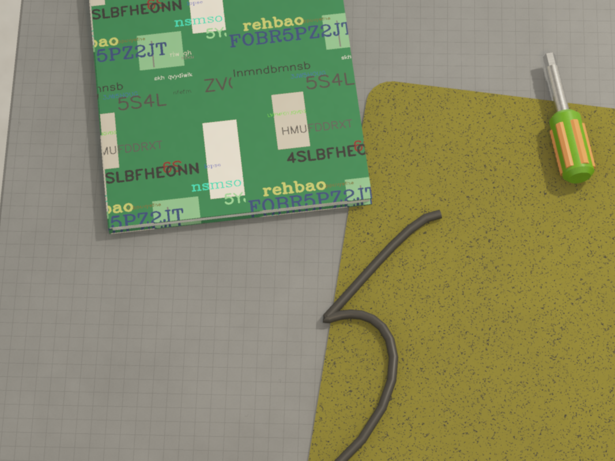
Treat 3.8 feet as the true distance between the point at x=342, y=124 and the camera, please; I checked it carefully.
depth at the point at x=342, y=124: 3.8 feet
